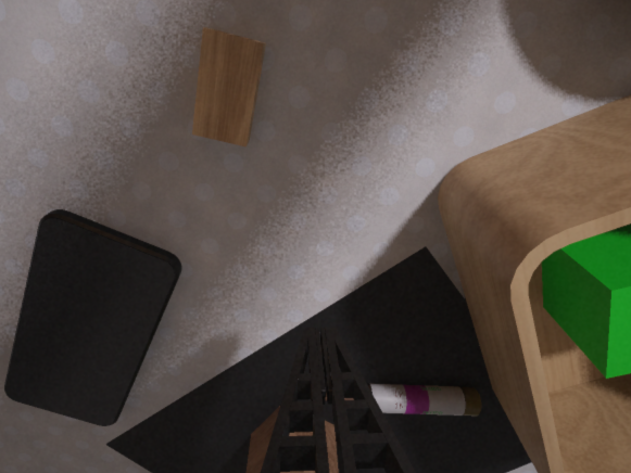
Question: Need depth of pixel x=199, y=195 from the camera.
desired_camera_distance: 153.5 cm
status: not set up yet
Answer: ~19.2 cm

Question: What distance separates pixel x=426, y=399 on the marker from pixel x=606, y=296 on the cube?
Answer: ~12.5 cm

